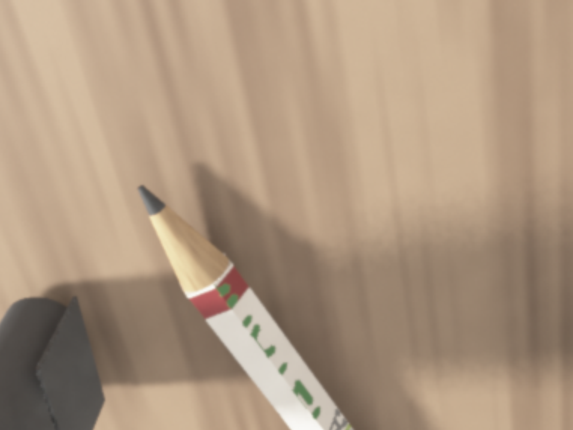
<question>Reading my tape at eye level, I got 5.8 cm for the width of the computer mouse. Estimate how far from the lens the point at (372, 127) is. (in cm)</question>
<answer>12.4</answer>
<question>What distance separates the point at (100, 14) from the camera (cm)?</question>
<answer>11.9</answer>
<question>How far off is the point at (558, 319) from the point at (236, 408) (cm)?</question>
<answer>6</answer>
